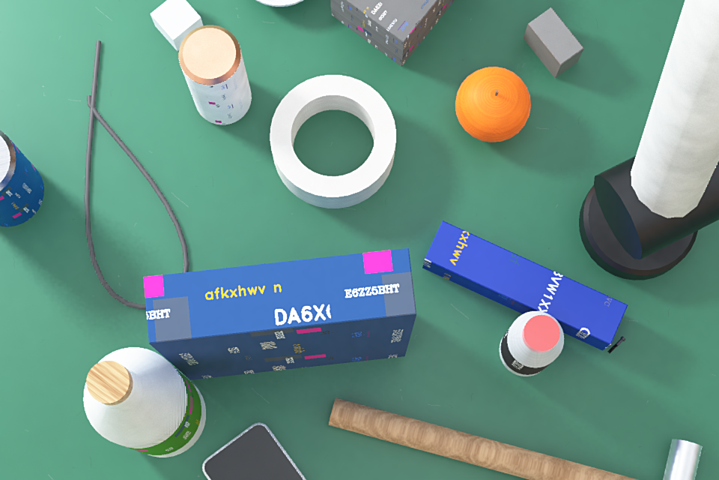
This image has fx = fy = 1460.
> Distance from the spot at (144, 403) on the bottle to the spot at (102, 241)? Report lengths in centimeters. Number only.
29.6
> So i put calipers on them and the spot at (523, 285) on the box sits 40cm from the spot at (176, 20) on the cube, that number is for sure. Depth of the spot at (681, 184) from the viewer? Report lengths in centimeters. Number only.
111.2
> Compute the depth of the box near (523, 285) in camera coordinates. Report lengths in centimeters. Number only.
128.6
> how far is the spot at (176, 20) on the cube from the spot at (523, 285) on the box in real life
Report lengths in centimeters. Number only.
40
